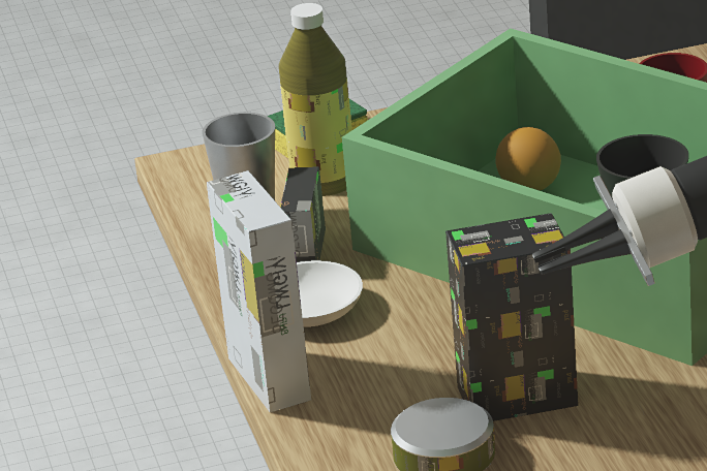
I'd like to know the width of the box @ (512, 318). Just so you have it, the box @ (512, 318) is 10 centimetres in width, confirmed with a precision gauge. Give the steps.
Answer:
Physical size ≈ 10.0 cm (from the question)
Answer: 10.0 cm
